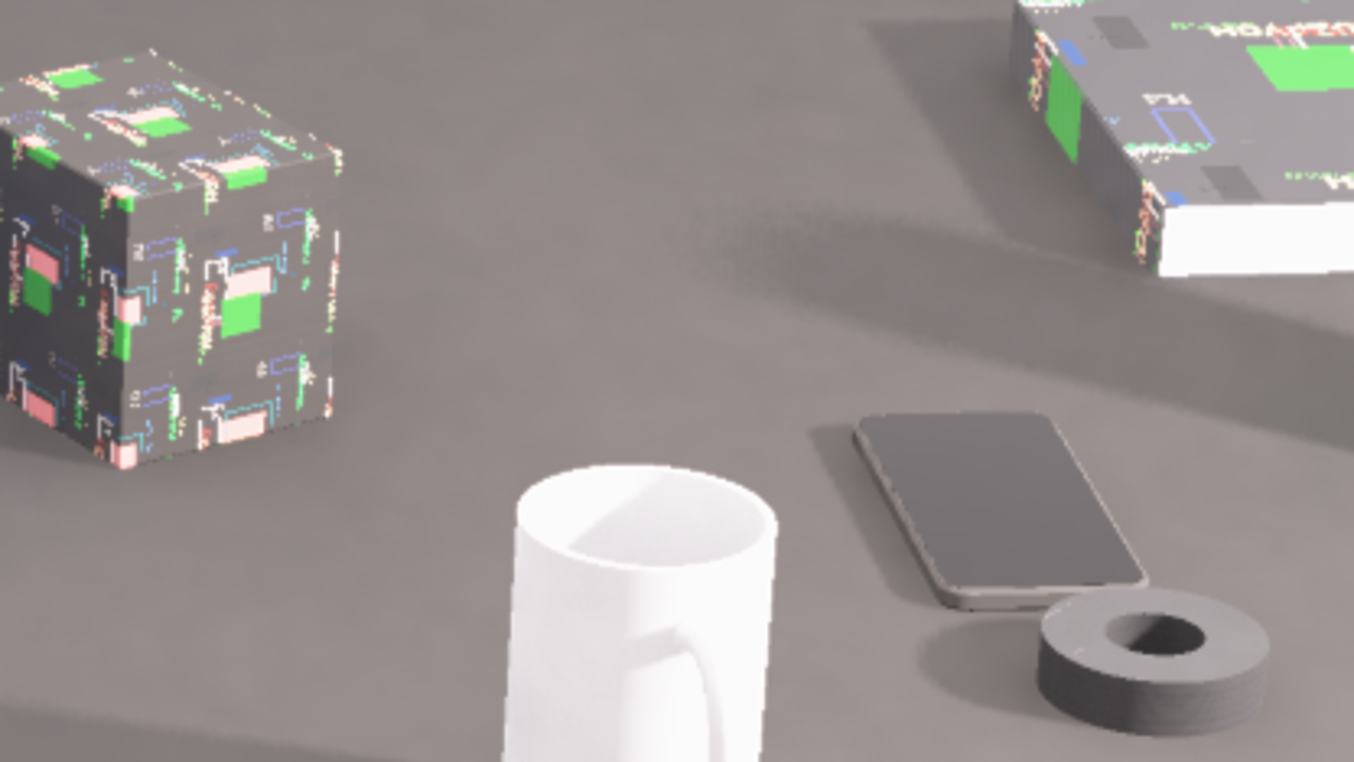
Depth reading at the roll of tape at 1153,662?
About 222cm
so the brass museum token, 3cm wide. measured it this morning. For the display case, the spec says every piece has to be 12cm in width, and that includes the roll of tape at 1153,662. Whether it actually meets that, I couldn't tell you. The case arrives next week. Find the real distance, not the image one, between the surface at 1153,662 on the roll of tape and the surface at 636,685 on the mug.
About 23cm
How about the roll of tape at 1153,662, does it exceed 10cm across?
No
